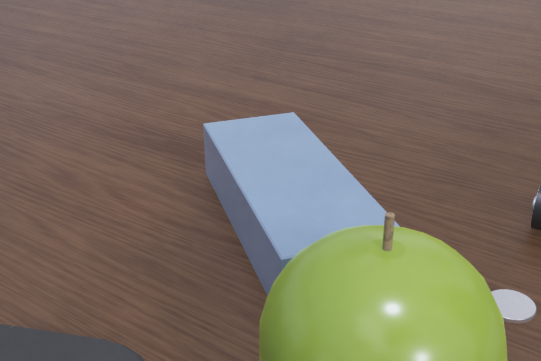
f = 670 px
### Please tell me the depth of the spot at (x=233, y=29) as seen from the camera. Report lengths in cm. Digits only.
60.7

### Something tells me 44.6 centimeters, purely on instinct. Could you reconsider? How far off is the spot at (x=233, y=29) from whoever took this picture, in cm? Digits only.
60.7

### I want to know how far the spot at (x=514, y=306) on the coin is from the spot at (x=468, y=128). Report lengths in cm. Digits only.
17.4

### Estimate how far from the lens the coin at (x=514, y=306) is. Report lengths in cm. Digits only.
24.7

